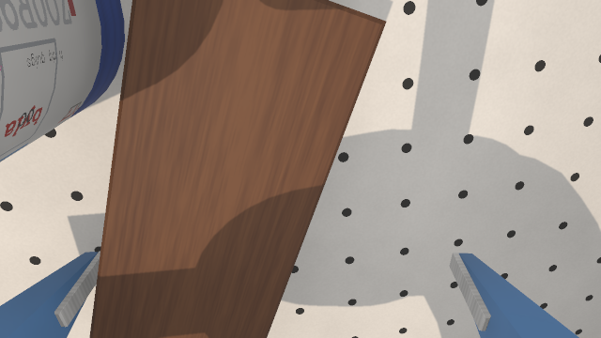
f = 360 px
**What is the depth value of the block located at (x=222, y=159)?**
about 7.9cm

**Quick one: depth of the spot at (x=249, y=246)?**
about 8.9cm

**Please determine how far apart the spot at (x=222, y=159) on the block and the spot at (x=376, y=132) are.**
about 4.8cm

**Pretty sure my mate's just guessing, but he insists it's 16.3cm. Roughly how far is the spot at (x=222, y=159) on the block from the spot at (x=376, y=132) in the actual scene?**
about 4.8cm

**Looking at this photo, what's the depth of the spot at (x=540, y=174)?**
about 11.9cm

